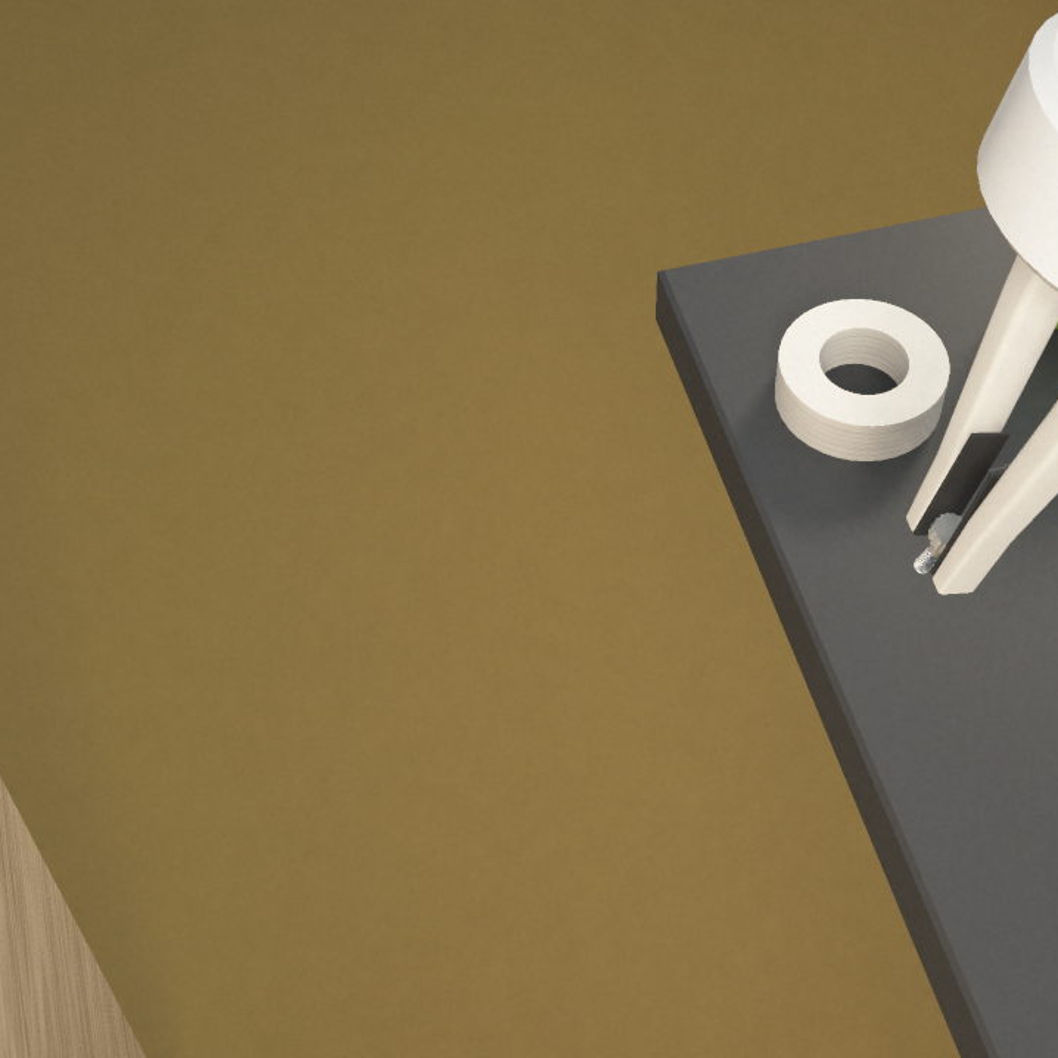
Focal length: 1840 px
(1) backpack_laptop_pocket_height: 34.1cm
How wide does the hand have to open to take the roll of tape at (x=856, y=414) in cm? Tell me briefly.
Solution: About 5.9cm.
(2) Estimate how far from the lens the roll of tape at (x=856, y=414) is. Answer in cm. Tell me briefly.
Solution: It's 63.4cm away.
